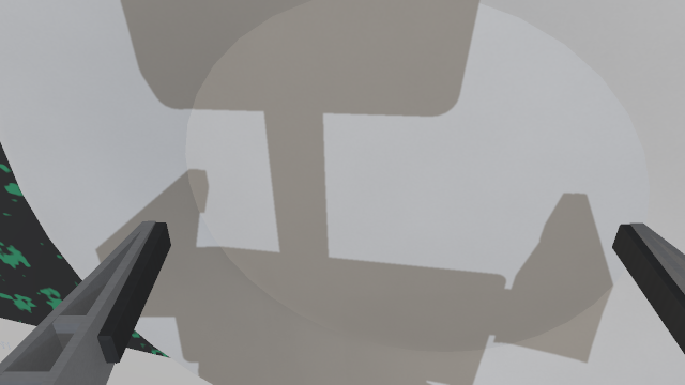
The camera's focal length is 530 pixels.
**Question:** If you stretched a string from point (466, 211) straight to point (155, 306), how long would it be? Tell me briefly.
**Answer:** 11.4 centimeters

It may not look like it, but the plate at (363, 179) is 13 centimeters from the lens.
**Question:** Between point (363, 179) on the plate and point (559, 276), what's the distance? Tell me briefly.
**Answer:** It comes to 5.6 centimeters.

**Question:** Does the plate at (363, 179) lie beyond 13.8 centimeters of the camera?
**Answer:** nope

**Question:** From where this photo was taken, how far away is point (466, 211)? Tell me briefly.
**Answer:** The depth is 12.9 centimeters.

